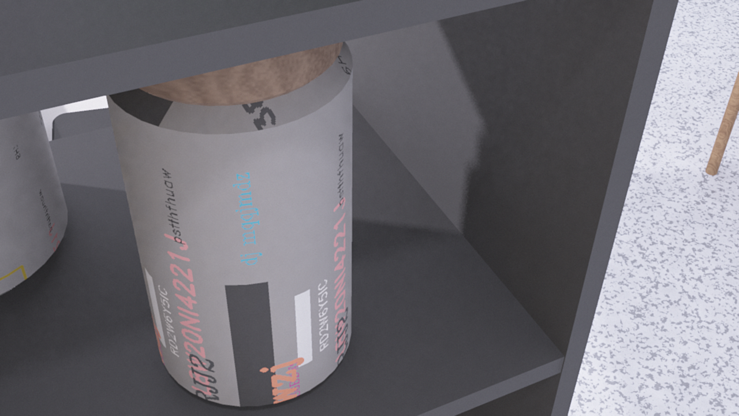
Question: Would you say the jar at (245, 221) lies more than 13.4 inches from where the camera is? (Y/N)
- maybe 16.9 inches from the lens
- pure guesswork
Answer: N

